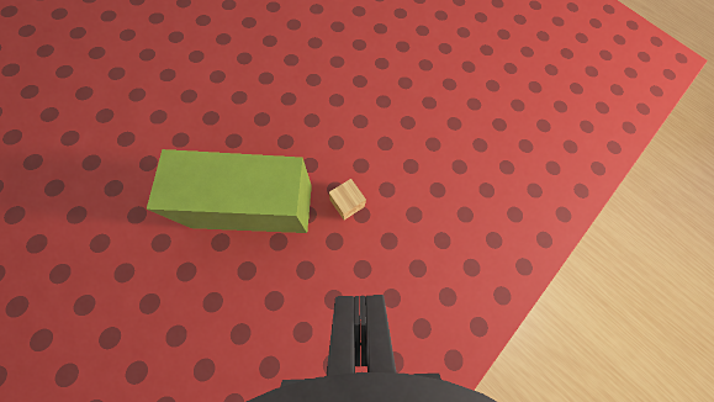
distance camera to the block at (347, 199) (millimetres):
315
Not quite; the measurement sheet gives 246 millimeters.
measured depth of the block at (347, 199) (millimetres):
246
